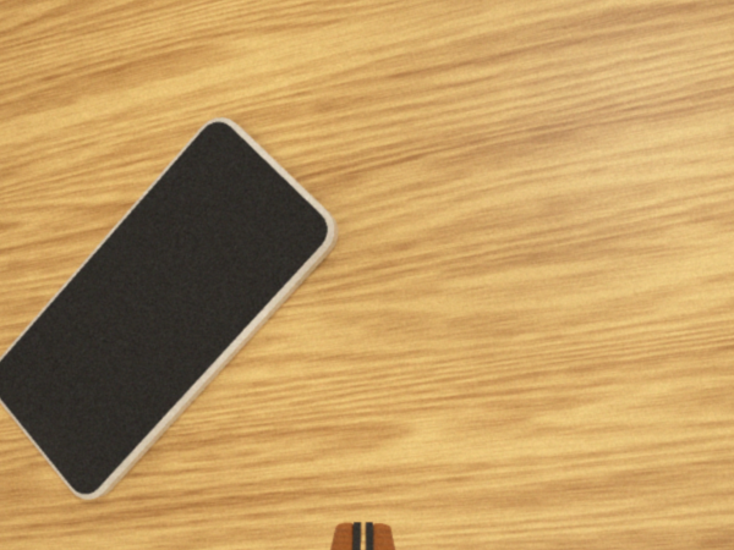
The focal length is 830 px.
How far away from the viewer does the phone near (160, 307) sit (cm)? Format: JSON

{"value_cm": 31.1}

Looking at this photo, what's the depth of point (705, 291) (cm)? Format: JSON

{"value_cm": 27.3}

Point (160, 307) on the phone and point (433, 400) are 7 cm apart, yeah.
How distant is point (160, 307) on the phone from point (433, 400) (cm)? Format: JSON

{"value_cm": 7}

